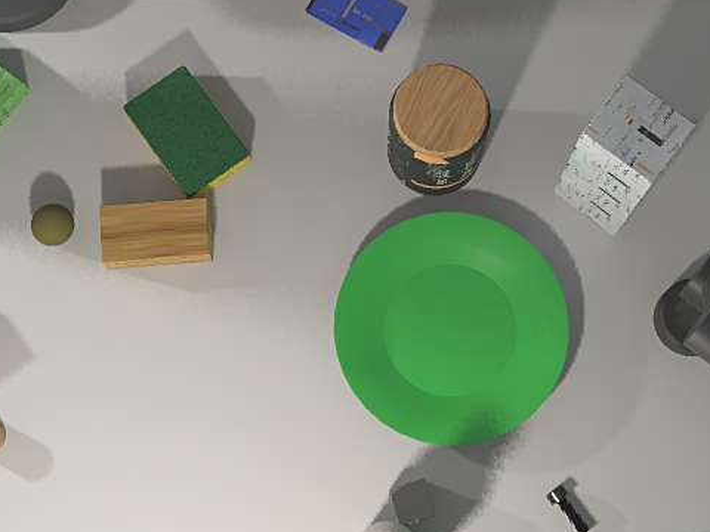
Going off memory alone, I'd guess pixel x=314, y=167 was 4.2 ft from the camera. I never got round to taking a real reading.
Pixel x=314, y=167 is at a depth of 5.1 ft.
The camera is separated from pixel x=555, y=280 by 5 ft.
